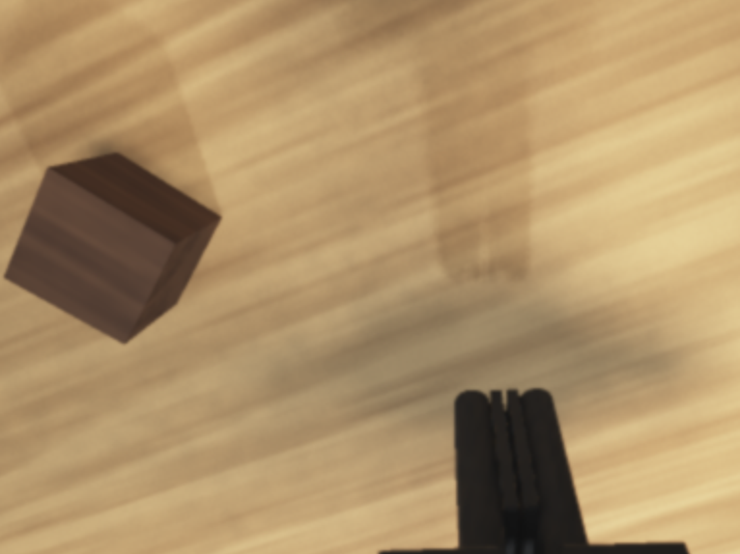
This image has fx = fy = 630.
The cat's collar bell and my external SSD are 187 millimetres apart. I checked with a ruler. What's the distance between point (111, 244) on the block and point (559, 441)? 87 millimetres
